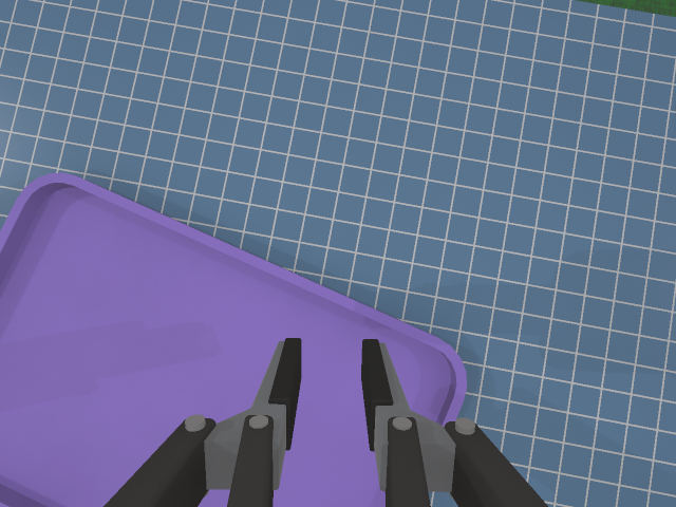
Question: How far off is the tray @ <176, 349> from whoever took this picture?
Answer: About 20.5 cm.

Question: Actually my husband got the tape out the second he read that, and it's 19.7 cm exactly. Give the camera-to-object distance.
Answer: 19.7 cm.

